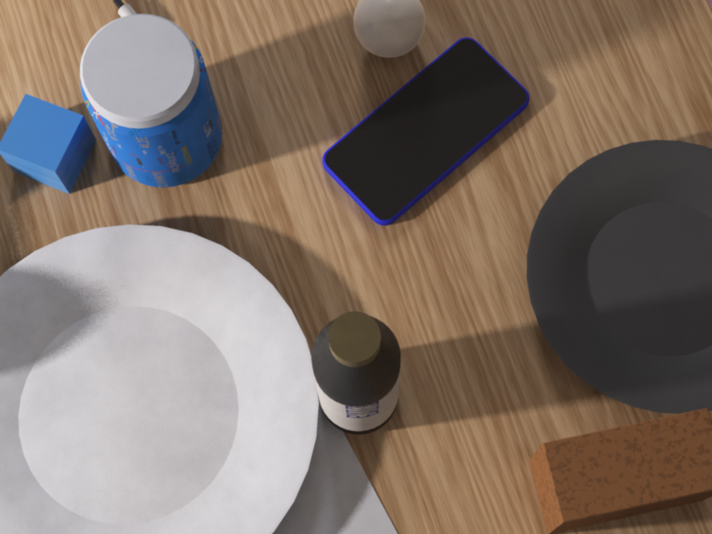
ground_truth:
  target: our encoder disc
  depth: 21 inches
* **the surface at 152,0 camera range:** 40.1 inches.
